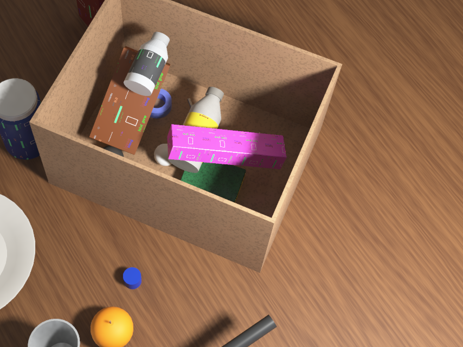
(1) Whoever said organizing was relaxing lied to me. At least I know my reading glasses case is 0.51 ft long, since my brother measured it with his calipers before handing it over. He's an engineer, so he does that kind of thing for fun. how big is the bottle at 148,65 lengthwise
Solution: Approximately 0.4 ft
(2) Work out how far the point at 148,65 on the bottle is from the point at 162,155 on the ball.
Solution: Approximately 0.6 ft
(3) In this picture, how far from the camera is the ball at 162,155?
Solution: Approximately 4.7 ft
